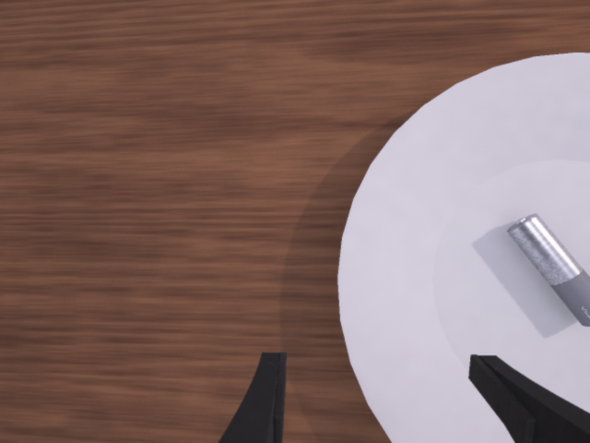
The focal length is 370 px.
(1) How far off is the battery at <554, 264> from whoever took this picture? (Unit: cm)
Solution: 15.5 centimetres.
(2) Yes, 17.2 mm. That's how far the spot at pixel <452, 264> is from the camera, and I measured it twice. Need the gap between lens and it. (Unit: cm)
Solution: I think there's been a mix-up: it looks like 17.2 centimetres, not 17.2 mm.
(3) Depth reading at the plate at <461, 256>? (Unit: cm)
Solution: 17.2 centimetres.
